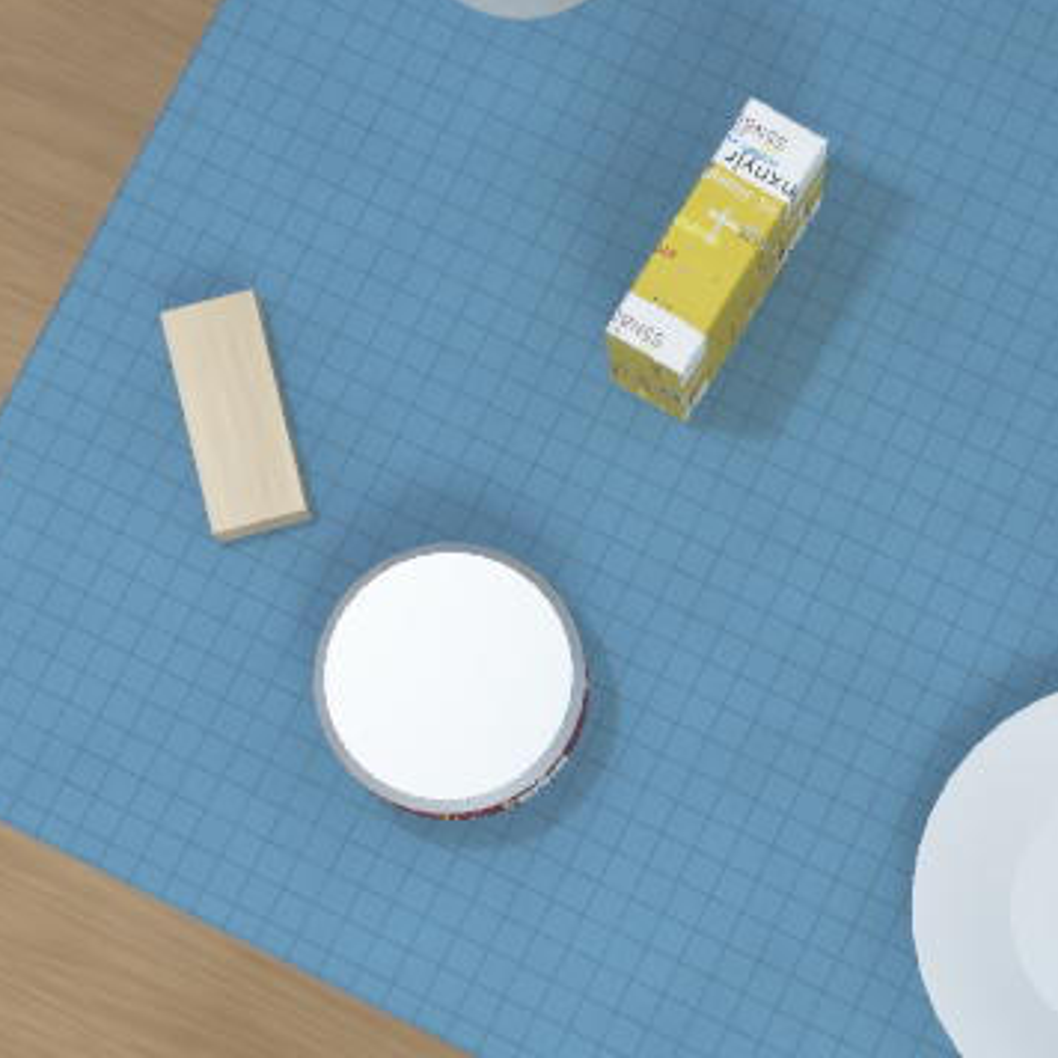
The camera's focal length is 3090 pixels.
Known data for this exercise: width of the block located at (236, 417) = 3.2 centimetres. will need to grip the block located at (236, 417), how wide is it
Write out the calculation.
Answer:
True span ≈ 3.2 cm (as stated)
No estimate is needed, so the answer is 3.2 cm.
